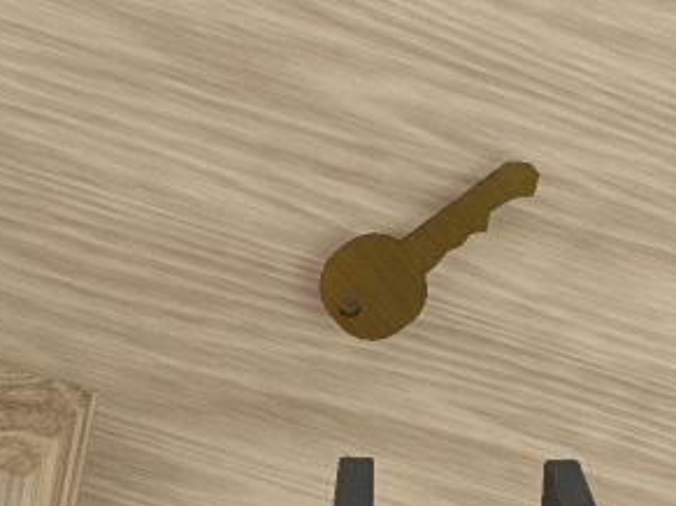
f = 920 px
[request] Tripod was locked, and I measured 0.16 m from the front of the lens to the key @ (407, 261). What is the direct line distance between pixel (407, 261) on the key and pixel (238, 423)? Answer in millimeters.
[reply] approx. 46 millimeters
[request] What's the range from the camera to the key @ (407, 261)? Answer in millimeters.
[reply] 160 millimeters
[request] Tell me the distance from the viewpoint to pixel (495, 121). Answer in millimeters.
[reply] approx. 156 millimeters
